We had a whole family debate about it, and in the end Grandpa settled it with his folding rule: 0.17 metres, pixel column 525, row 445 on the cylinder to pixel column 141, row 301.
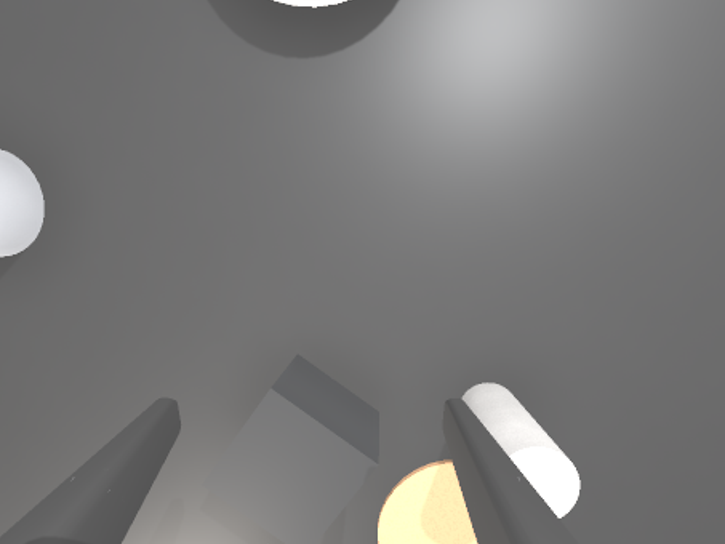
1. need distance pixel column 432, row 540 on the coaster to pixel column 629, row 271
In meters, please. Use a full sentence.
As the crow flies, pixel column 432, row 540 on the coaster to pixel column 629, row 271 is 0.149 metres.
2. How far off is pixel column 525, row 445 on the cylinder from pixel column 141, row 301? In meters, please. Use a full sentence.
The segment joining pixel column 525, row 445 on the cylinder and pixel column 141, row 301 has a length of 0.17 metres.
